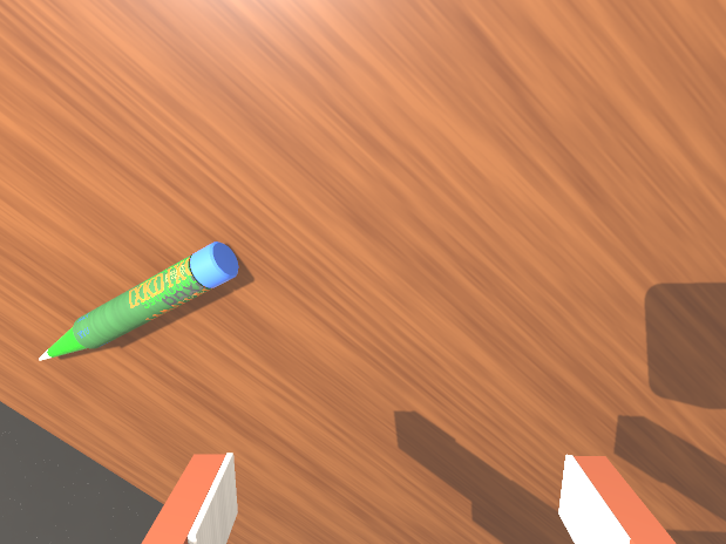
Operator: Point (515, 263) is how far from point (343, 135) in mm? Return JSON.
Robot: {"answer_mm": 94}
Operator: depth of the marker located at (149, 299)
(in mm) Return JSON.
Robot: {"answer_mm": 219}
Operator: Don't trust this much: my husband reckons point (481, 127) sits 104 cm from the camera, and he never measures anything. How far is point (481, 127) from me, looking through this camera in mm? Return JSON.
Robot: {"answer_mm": 182}
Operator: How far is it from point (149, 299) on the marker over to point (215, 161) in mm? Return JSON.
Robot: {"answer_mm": 73}
